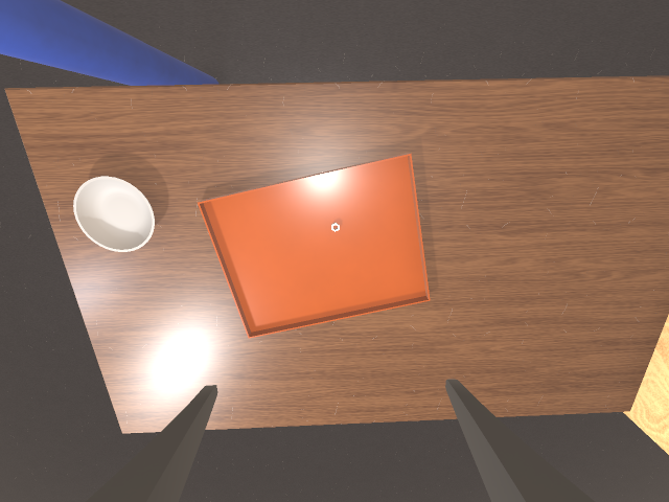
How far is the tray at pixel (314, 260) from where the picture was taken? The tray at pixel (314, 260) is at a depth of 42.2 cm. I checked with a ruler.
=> That's 42.2 cm.
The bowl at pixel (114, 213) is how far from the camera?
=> The camera is 39.1 cm from the bowl at pixel (114, 213).
